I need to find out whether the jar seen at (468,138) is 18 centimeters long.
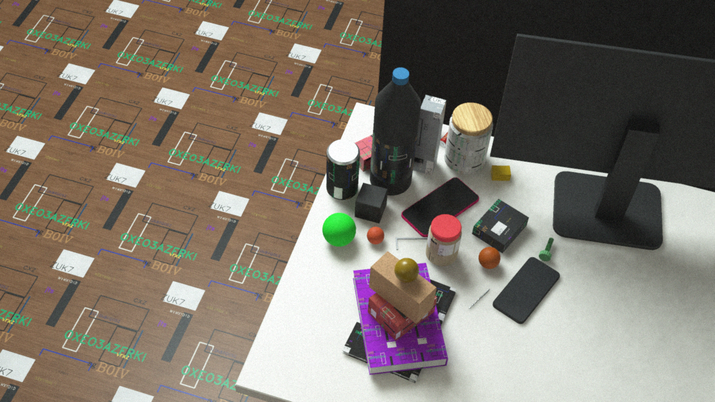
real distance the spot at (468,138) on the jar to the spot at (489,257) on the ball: 25 centimeters.
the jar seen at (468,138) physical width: 9 centimeters.
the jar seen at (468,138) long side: 15 centimeters.
